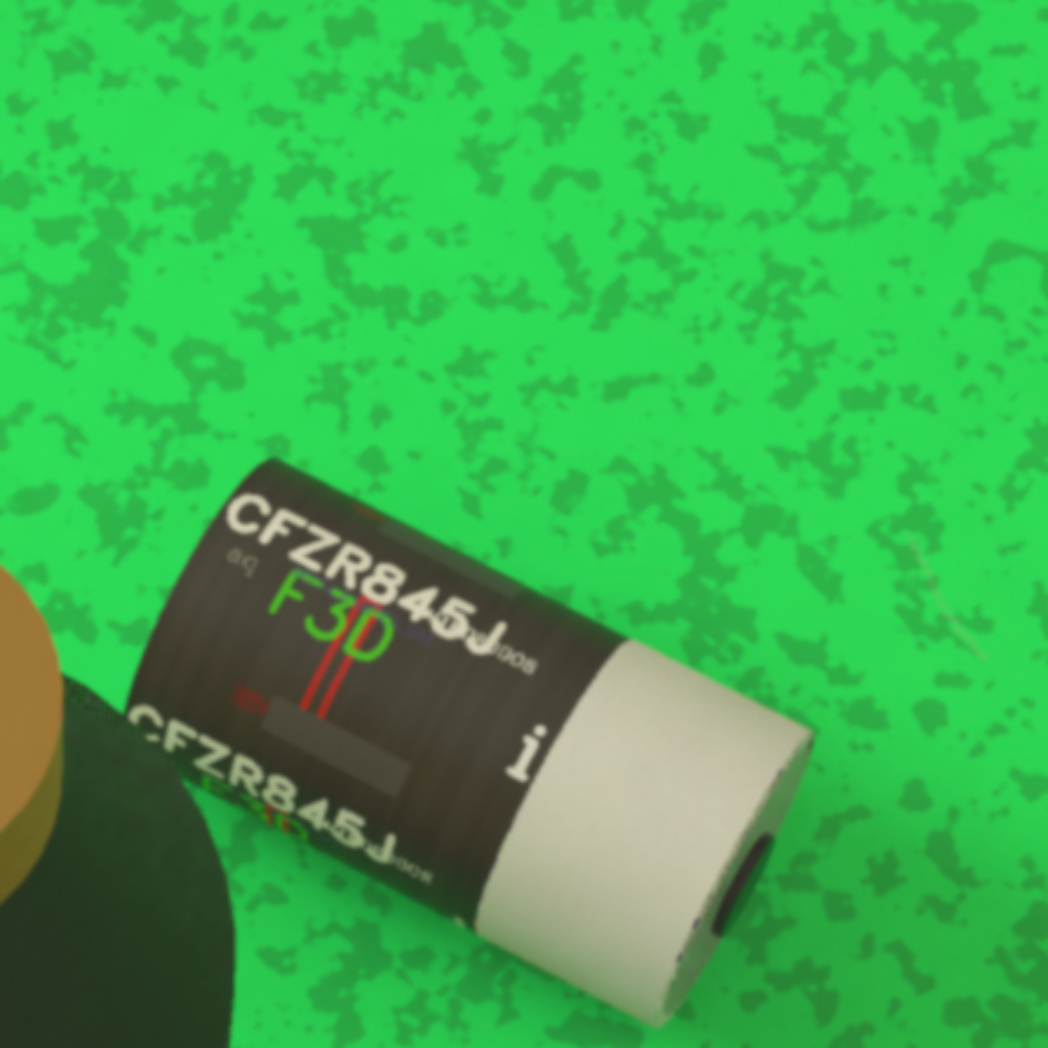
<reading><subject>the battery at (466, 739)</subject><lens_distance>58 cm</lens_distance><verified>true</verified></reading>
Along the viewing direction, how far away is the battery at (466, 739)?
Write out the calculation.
Depth: about 58.0 cm (your figure)
No estimate is needed, so the answer is 58.0 cm.
